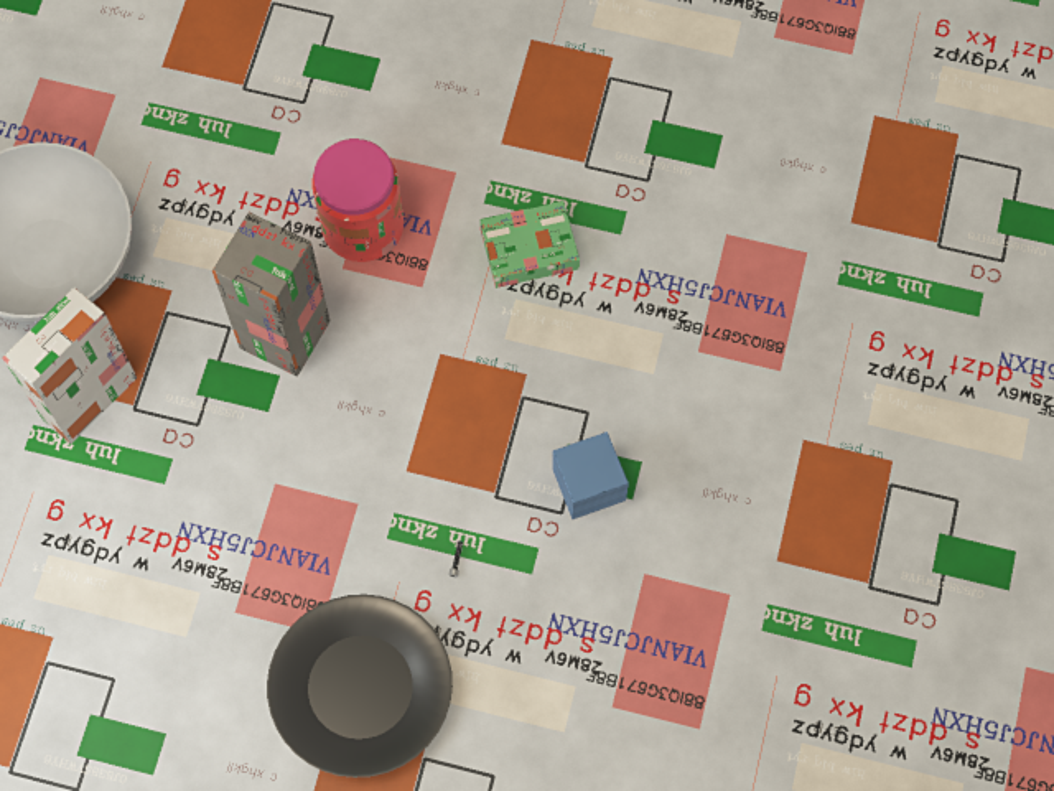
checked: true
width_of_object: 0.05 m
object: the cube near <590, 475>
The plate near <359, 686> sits 1.61 m from the camera.
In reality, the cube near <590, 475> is 0.05 m wide.
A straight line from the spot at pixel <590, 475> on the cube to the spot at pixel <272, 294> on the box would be 0.29 m long.
